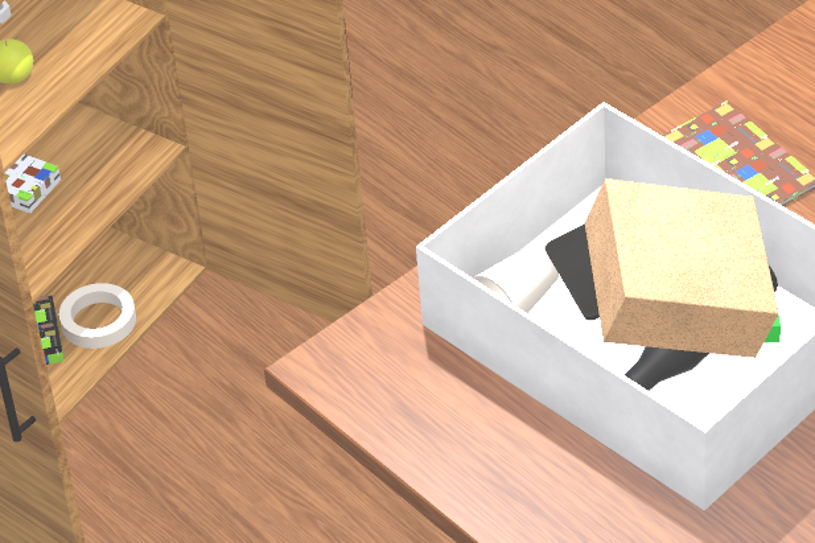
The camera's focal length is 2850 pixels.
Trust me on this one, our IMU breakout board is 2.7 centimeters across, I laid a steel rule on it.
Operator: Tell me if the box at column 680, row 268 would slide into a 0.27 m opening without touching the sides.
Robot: yep
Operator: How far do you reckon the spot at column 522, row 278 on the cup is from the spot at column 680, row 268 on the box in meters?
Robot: 0.22 m
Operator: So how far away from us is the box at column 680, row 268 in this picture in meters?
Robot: 2.93 m
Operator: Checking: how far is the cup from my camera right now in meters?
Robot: 3.06 m
